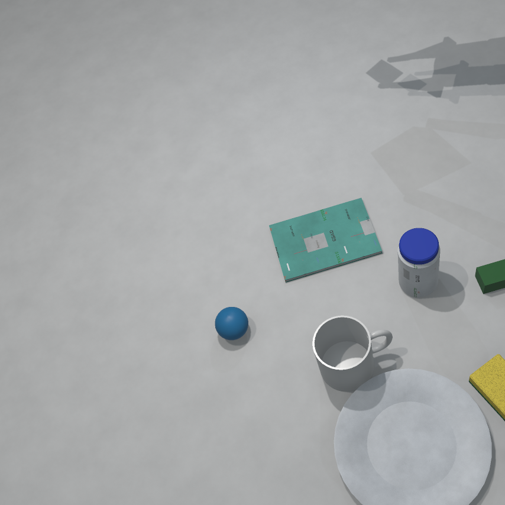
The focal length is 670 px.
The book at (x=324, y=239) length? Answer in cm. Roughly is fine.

About 18 centimeters.

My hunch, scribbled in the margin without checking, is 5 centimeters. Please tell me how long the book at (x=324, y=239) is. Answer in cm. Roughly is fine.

About 18 centimeters.

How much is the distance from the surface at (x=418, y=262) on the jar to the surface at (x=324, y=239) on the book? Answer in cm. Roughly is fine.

About 23 centimeters.

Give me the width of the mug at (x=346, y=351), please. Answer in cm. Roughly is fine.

About 11 centimeters.

